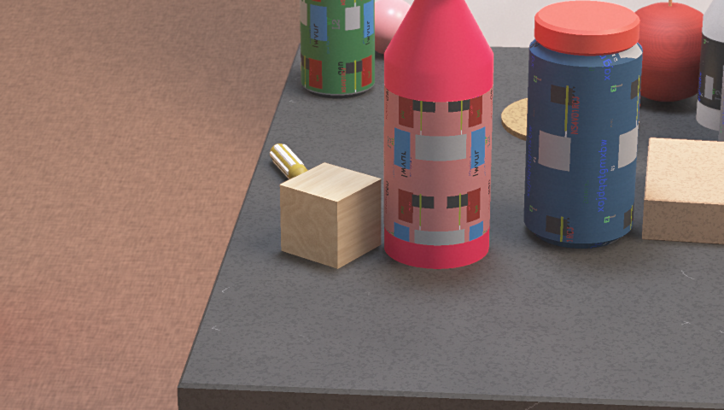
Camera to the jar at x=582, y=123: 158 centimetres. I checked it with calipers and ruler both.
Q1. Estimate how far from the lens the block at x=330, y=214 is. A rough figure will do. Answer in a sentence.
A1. That's 158 centimetres.

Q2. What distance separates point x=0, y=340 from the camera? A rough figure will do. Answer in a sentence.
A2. It's 390 centimetres away.

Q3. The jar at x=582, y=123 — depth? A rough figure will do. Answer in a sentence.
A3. The depth is 158 centimetres.

